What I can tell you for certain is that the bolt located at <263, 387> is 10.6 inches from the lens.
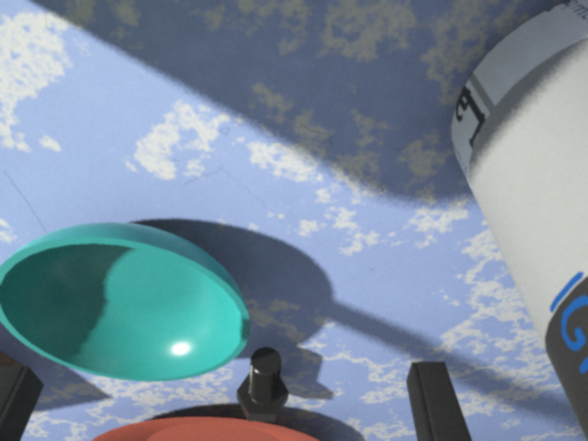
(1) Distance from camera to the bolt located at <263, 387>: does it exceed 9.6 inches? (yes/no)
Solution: Yes.
